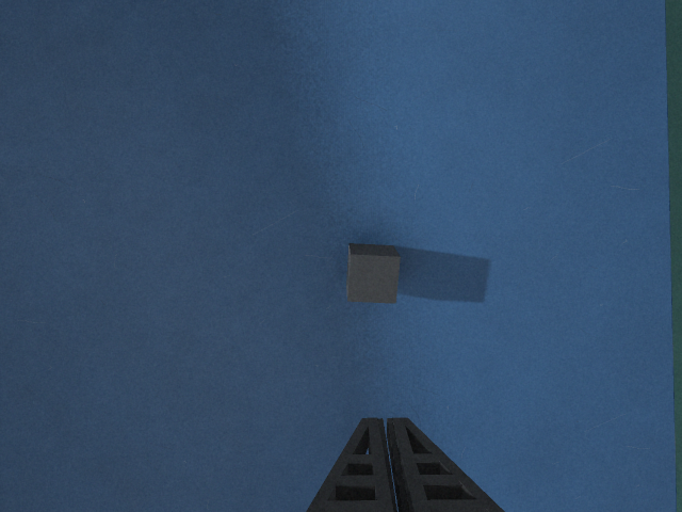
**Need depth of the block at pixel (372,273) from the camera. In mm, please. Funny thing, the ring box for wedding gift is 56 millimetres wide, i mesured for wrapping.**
208 millimetres

